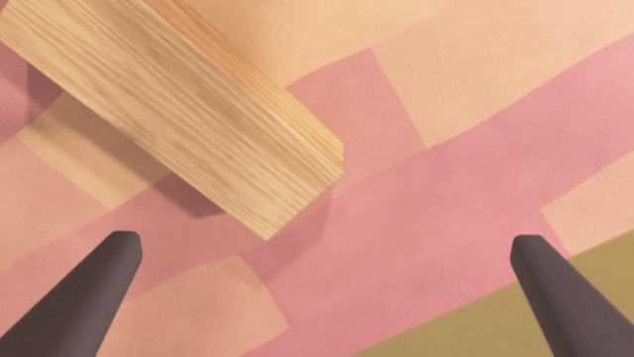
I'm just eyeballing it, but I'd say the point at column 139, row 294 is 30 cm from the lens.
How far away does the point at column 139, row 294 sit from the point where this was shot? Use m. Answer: About 0.309 meters.
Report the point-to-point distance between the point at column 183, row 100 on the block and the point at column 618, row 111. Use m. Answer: About 0.181 meters.
